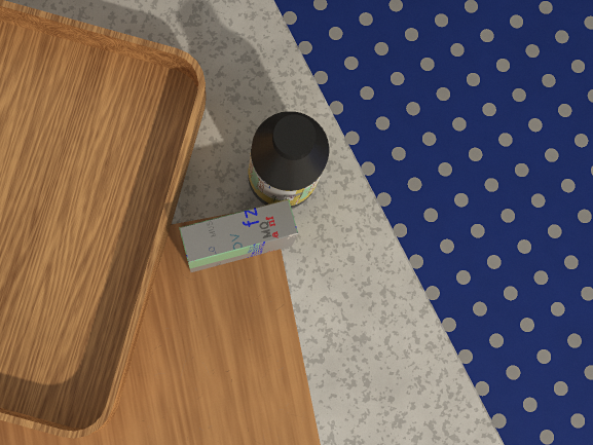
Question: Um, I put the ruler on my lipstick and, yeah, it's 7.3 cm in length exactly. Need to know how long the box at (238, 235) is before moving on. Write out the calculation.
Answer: Distance from the camera ≈ 75.4 cm
Opposite edges: (185, 249), (294, 221)
Apparent span = √((294 − 185)² + (249 − 221)²) = 113 px
Focal length ≈ 1000 px
Real span = distance from the camera × apparent span ÷ focal length = 75.4 × 113 ÷ 1000 = 8.5 cm
